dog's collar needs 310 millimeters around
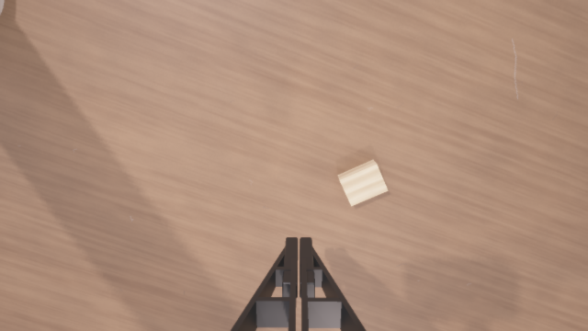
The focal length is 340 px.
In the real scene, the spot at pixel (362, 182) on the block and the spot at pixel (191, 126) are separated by 118 millimeters, point to point.
